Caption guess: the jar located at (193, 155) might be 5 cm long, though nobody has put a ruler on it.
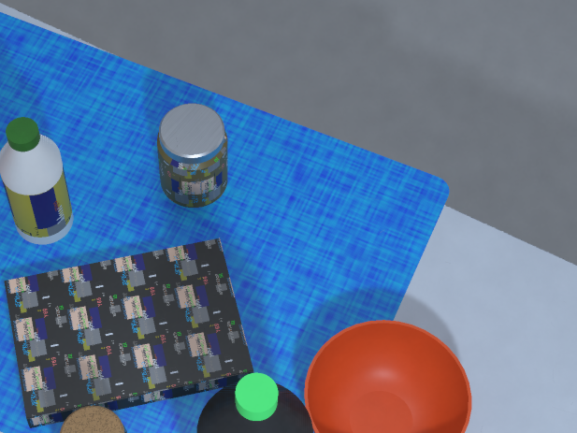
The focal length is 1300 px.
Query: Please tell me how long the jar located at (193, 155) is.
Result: Probably 11 cm.
